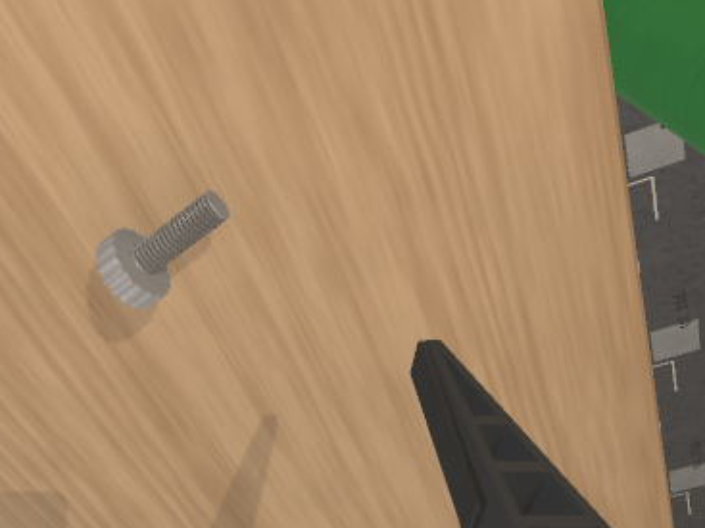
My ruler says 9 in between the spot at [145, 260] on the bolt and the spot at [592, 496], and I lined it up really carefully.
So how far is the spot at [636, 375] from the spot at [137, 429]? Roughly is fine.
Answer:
7 in
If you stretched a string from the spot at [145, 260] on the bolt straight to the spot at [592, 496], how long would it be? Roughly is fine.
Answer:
9 in
